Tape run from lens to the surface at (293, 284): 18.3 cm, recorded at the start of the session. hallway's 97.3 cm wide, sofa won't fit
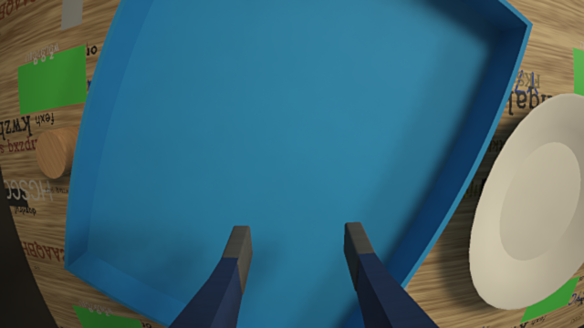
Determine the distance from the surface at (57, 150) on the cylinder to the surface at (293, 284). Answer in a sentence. The segment joining the surface at (57, 150) on the cylinder and the surface at (293, 284) has a length of 17.5 cm.
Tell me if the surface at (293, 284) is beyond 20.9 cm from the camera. No
